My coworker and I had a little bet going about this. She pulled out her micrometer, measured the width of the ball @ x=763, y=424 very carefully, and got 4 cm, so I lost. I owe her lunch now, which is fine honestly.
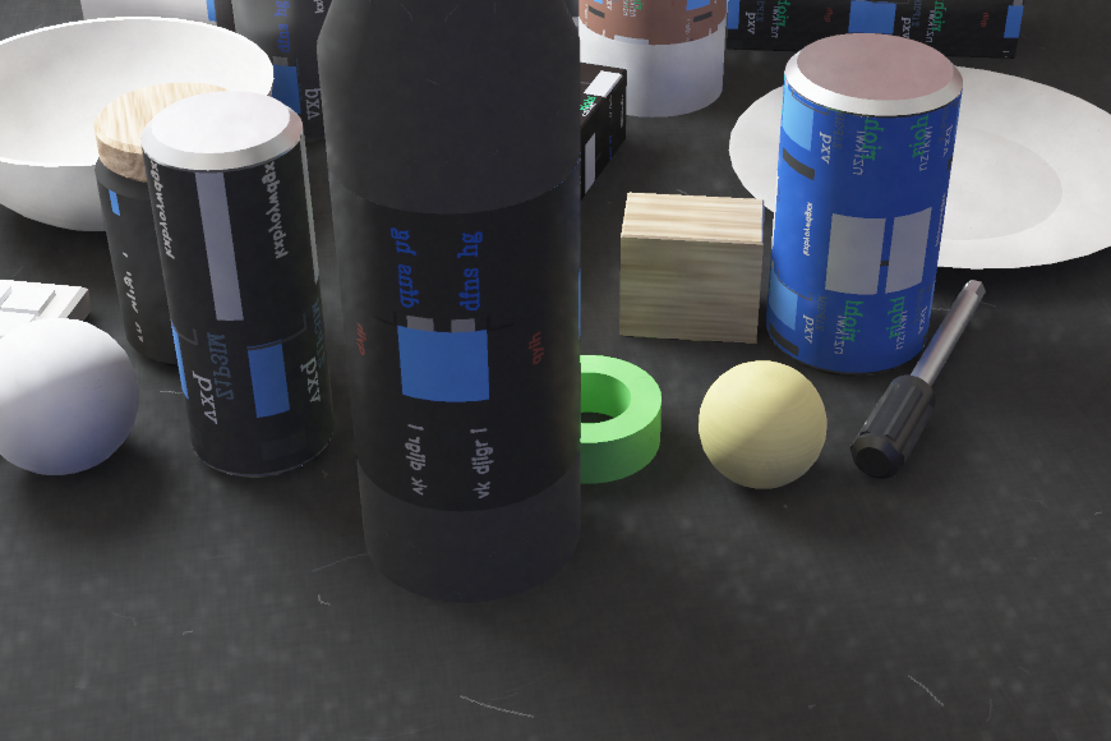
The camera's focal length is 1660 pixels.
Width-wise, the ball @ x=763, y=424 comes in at 4 cm.
